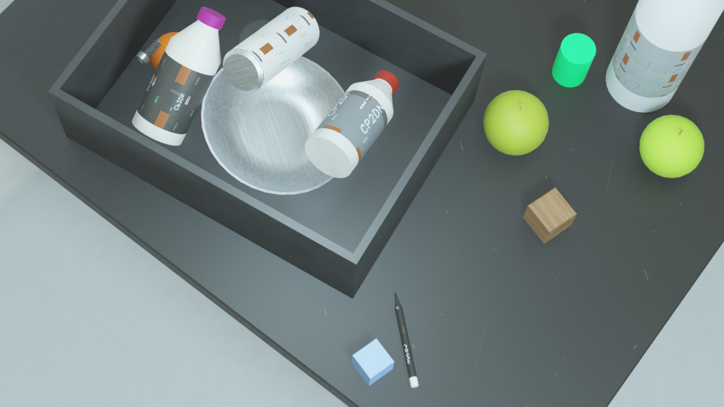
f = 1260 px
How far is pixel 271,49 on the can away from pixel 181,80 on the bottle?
0.11 m.
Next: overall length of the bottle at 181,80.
0.16 m.
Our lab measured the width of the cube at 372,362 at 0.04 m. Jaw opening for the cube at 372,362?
0.04 m.
